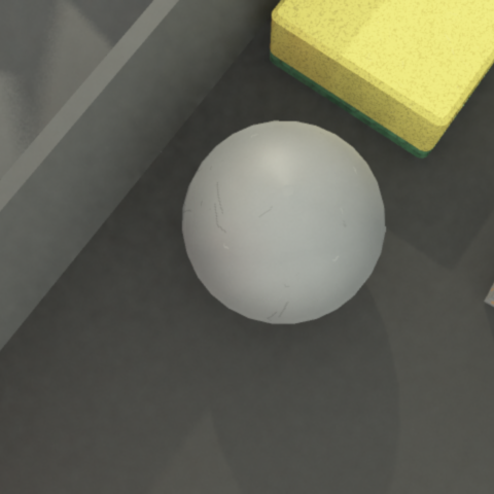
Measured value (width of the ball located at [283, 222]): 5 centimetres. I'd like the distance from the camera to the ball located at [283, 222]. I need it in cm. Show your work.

Real span = 5.0 cm (as stated)
Endpoints: (182, 222), (384, 222)
Apparent span = 384 − 182 = 202 px
Focal length ≈ 760 px
Distance from the camera = focal length × real span ÷ apparent span = 760 × 5.0 ÷ 202 = 18.8 cm
